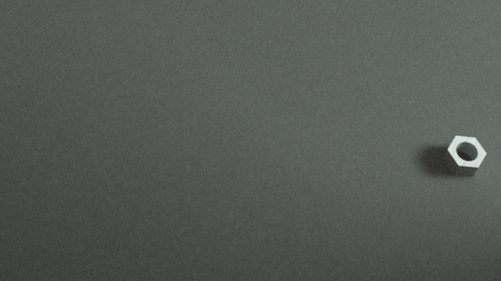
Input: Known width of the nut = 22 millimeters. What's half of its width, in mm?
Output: 11 millimeters
